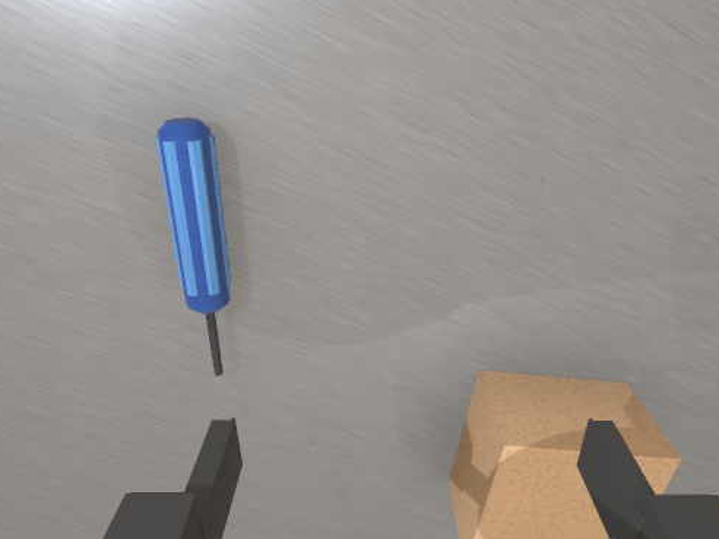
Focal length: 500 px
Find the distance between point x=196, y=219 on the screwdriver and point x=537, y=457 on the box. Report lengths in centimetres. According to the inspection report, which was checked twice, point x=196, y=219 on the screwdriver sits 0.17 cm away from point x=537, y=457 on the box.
That 0.17 cm doesn't fit this picture. I'd estimate 15.4 cm.
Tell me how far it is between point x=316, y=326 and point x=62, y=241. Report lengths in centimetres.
10.7 cm.
